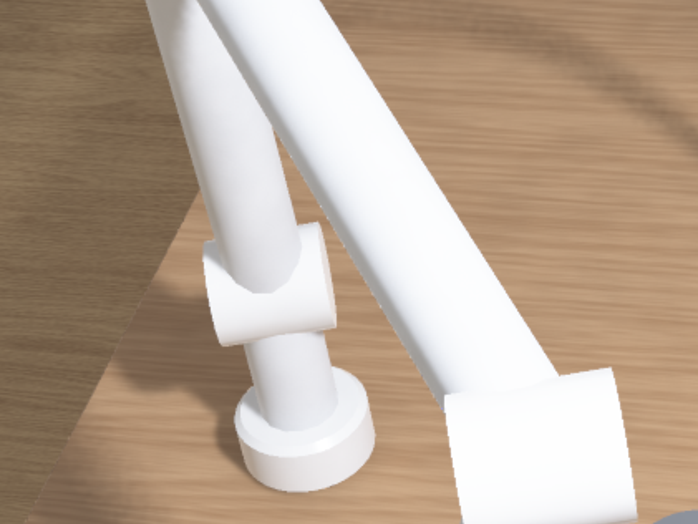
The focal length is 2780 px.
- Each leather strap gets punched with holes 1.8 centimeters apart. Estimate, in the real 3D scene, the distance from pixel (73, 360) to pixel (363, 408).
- Around 154.7 centimeters.
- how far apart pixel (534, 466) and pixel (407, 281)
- Around 9.9 centimeters.
